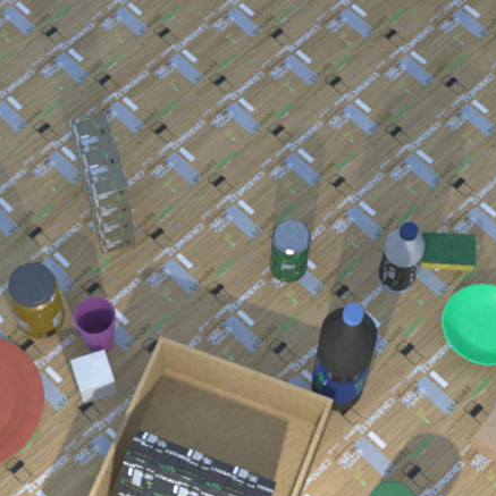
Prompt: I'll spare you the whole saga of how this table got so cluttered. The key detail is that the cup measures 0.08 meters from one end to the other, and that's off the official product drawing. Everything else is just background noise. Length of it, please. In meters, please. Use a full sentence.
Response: The overall length of the cup works out to 0.08 meters.

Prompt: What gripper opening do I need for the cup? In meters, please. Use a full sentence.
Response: Width-wise, the cup comes in at 0.05 meters.

